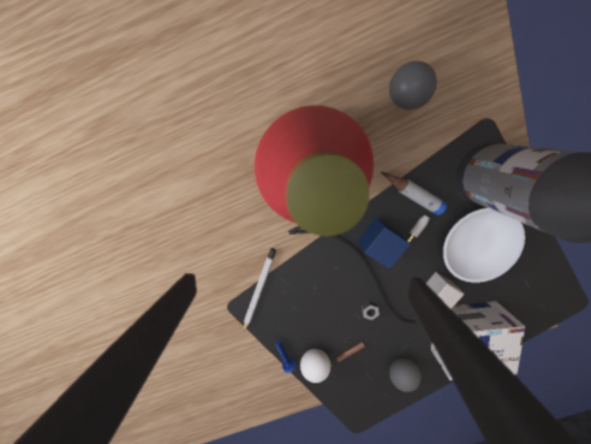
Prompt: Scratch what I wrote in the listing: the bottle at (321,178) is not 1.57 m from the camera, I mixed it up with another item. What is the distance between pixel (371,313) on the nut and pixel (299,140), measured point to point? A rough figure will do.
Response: Roughly 0.31 m.

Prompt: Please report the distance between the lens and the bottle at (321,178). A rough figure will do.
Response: Maybe 0.1 m.

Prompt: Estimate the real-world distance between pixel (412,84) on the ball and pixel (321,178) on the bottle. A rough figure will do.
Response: It comes to 0.21 m.

